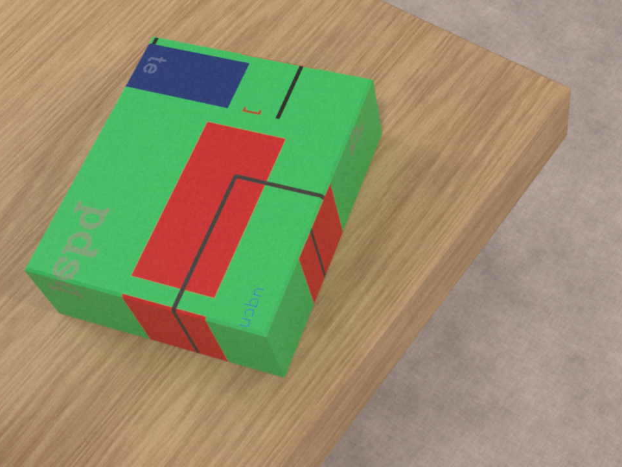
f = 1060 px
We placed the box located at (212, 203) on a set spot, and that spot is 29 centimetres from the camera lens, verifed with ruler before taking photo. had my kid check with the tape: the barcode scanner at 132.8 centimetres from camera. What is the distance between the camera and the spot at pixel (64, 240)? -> 29.1 centimetres
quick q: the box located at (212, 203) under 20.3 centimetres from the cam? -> Nope
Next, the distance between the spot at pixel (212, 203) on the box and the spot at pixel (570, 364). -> 101.9 centimetres
